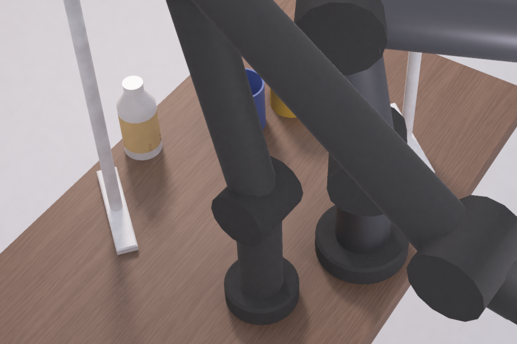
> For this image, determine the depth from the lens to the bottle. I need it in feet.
approx. 4.6 feet
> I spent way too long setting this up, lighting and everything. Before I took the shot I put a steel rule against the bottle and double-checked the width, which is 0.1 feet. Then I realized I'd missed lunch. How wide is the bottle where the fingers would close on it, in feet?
0.1 feet
